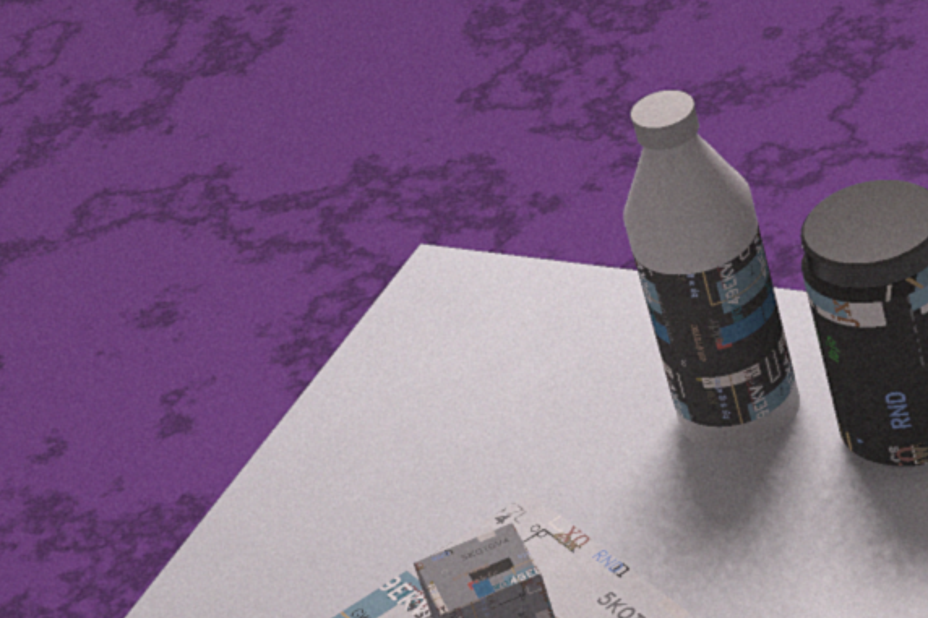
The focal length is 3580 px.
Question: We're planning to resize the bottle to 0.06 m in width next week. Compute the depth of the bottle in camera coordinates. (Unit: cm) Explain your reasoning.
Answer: True size ≈ 6.2 cm
Edges: (641, 285), (765, 253)
Apparent size = sqrt((765 - 641)^2 + (285 - 253)^2) = 128 px
Depth = focal length * true size / apparent size = 3580 * 6.2 / 128 = 173.4 cm
